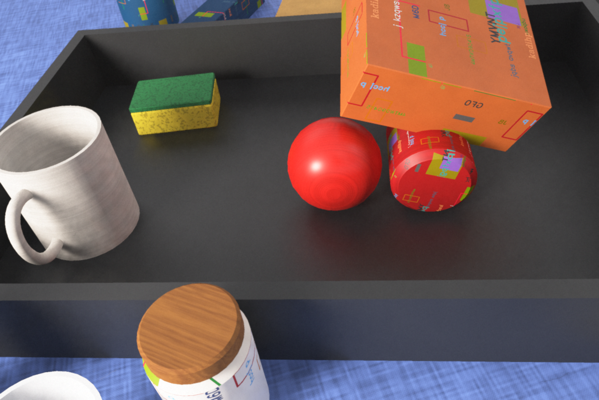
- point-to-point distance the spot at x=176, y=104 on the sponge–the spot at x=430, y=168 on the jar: 29 centimeters
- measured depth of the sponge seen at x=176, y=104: 57 centimeters
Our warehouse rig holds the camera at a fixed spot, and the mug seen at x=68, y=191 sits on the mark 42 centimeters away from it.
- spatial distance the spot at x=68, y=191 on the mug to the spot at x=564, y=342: 38 centimeters
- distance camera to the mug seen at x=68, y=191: 42 centimeters
